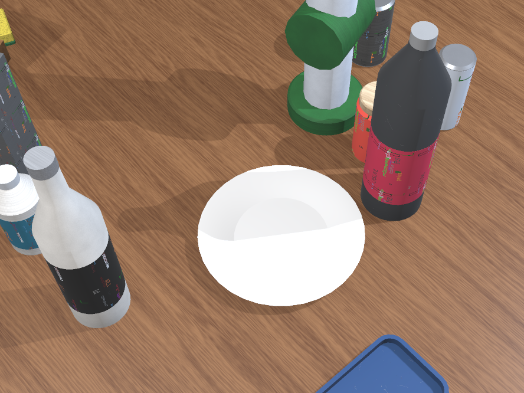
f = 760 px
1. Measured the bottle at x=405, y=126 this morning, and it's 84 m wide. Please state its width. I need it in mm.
I think there's been a mix-up: it looks like 84 millimeters, not 84 m.
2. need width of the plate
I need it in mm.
approx. 227 millimeters
